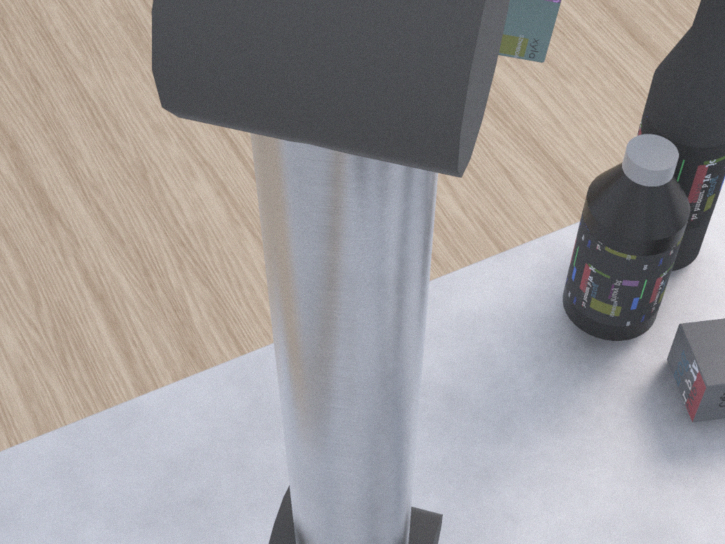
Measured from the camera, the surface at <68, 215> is 79.4 inches away.
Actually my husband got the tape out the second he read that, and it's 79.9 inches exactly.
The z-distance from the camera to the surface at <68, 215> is 79.9 inches.
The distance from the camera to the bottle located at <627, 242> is 31.5 inches.
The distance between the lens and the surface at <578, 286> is 33.6 inches.
